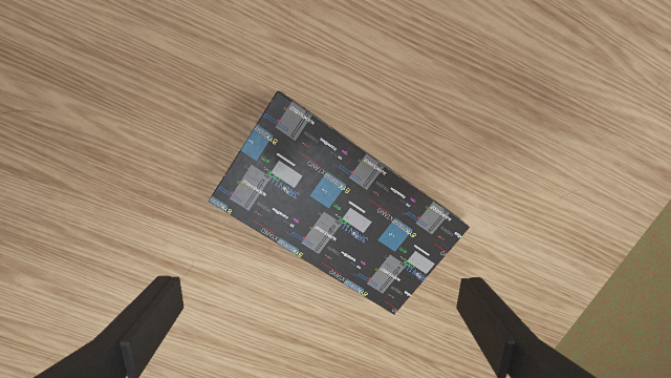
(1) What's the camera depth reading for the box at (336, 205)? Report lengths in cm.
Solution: around 20.5 cm
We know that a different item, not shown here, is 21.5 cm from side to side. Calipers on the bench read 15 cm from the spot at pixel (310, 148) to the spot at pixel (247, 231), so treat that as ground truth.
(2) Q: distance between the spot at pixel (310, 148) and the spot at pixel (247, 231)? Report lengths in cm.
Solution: 15 cm
